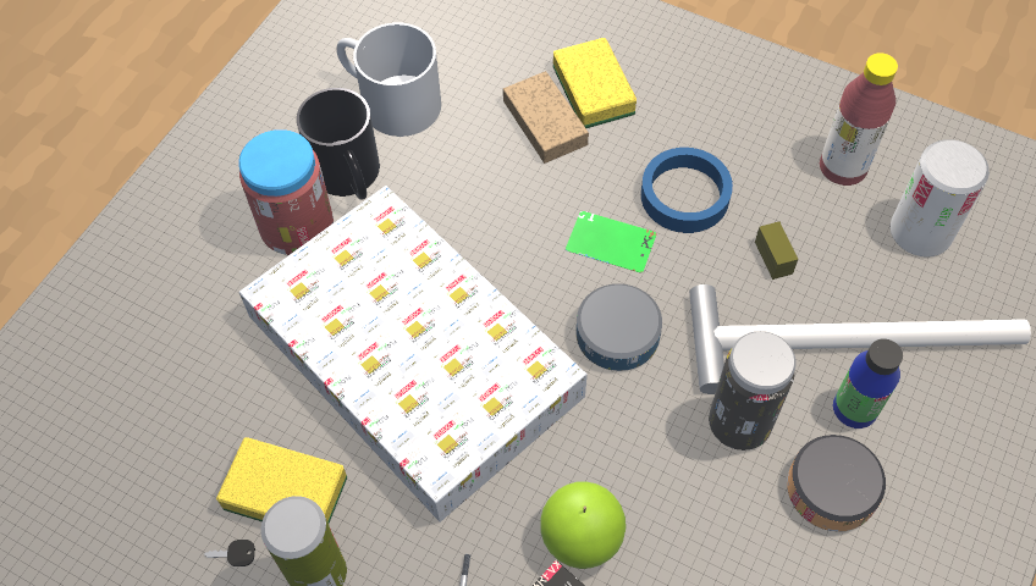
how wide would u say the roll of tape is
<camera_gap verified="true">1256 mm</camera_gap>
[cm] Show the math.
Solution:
Depth: about 125.6 cm (as stated)
Opposite edges: (642, 190), (731, 190)
Span in the image = 731 - 642 = 89 px
Focal length: about 1180 px
True span = depth * span in the image / focal length = 125.6 * 89 / 1180 = 9.5 cm
